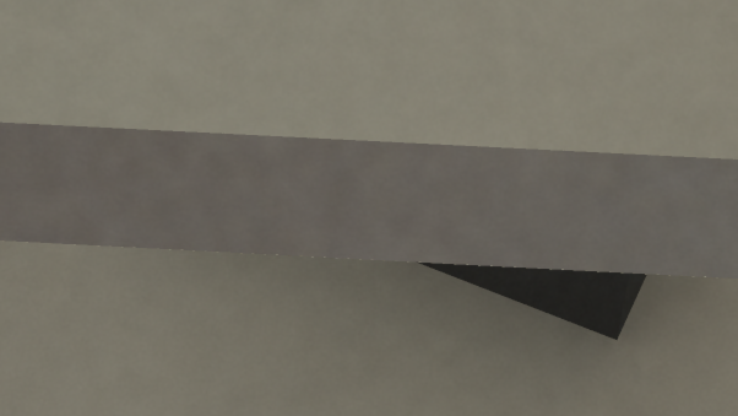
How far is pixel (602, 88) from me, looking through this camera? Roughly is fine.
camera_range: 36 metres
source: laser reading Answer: Roughly 0.19 metres. The 36 metres figure must have the wrong number or unit.
